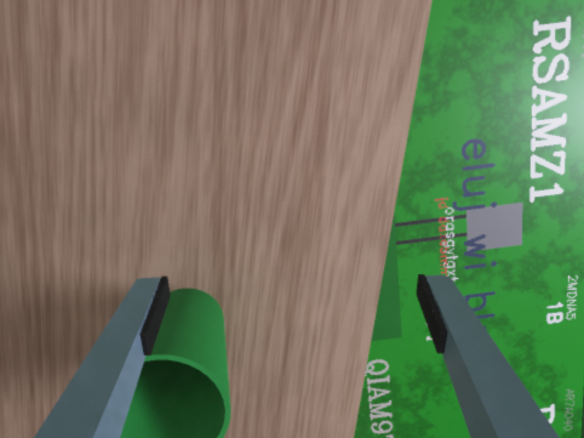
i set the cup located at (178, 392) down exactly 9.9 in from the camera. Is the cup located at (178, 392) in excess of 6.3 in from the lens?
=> Yes
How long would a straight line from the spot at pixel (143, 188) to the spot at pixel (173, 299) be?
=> About 2.2 in
